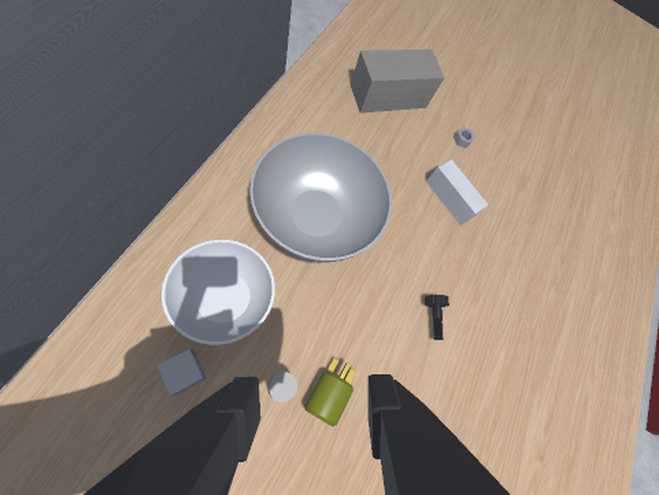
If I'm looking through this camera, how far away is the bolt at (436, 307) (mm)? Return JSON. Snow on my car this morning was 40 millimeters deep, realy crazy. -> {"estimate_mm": 428}
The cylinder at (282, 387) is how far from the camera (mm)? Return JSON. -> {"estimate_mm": 341}
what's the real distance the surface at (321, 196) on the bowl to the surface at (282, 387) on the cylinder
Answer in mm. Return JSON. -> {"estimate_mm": 237}
